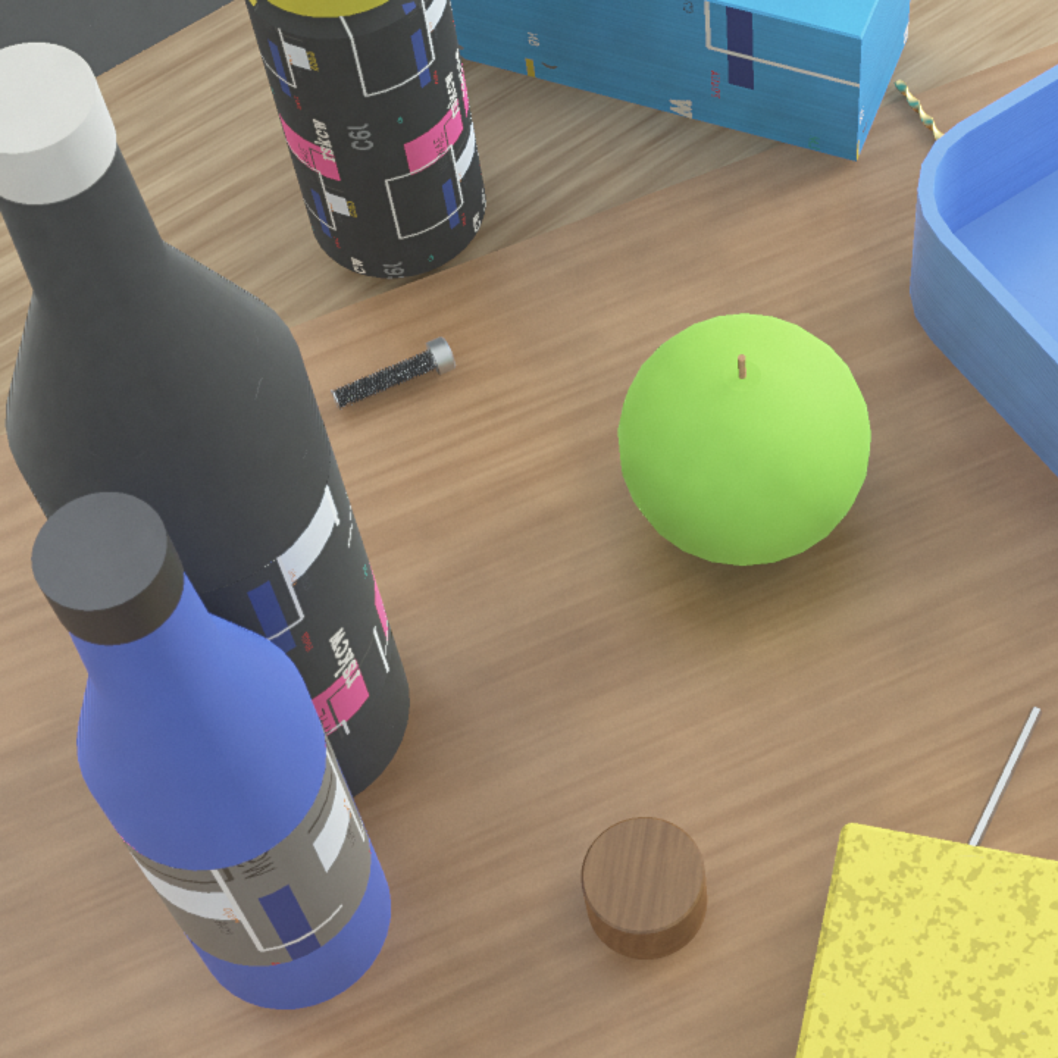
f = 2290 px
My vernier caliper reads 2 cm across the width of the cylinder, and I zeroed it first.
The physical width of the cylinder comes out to 2 cm.
